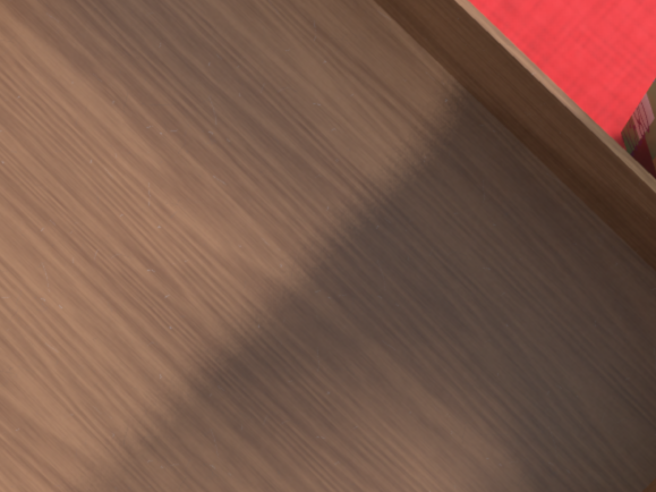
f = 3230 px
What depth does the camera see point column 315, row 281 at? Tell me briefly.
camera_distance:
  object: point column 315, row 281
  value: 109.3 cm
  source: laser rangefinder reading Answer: 109.3 cm from the camera.
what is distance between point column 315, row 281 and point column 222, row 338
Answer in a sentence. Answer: It comes to 3.7 cm.
